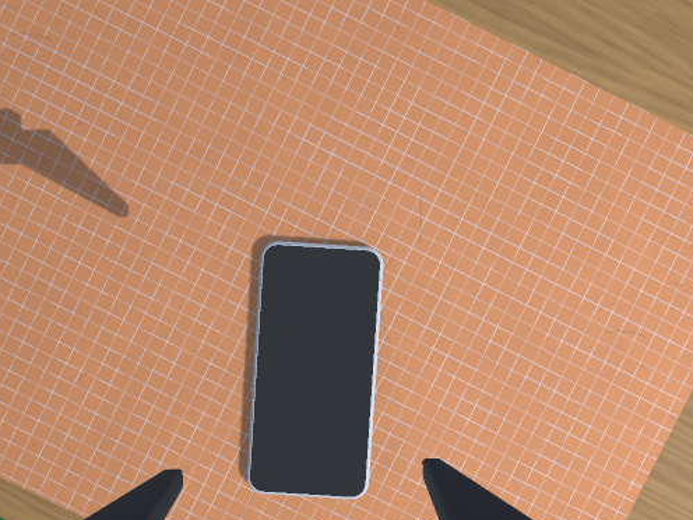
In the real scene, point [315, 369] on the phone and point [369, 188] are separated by 10.6 cm, point to point.
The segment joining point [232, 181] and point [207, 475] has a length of 16.8 cm.
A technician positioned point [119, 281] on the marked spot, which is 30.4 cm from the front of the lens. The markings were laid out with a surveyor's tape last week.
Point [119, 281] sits 30.4 cm from the camera.
